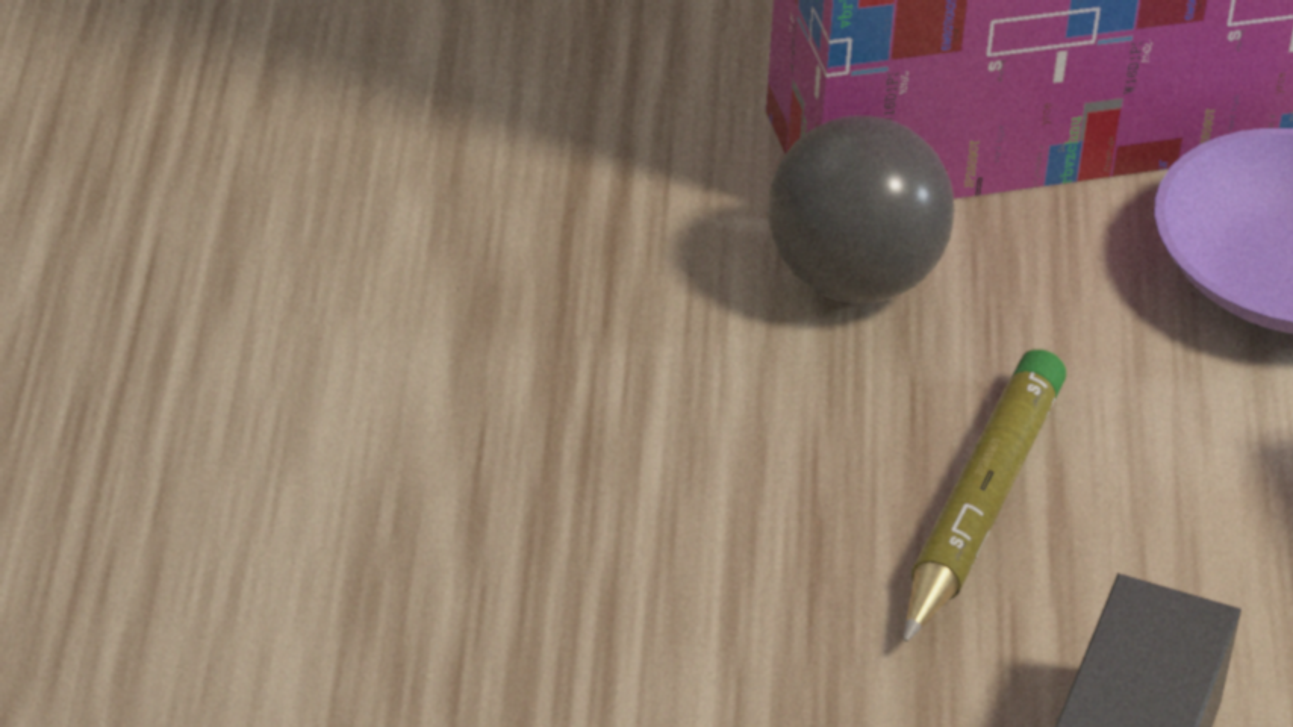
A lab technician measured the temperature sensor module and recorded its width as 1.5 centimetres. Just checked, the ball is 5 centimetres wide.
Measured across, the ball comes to 5 centimetres.
